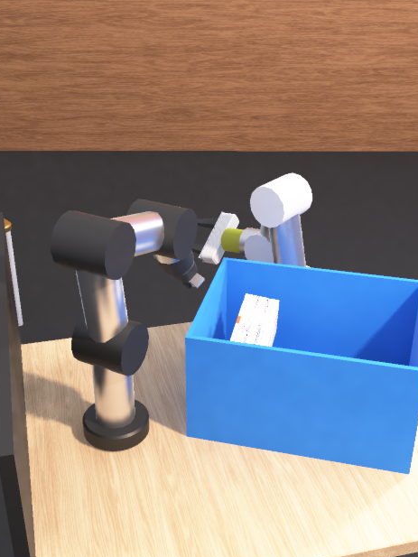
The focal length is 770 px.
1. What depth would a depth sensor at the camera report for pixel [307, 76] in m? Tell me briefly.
Maybe 4.76 m.
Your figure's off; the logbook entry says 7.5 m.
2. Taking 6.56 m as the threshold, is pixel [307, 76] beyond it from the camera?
Yes
